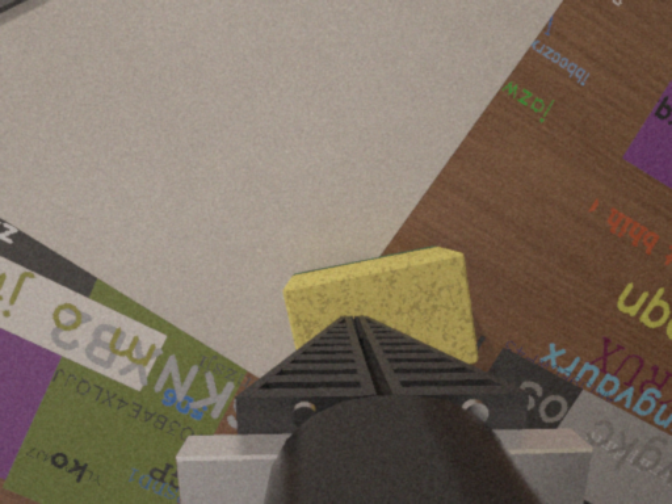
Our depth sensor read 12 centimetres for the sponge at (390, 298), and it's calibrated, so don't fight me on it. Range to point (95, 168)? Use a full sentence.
The camera sees point (95, 168) at a depth of 14 centimetres.
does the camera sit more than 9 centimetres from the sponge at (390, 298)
Yes.
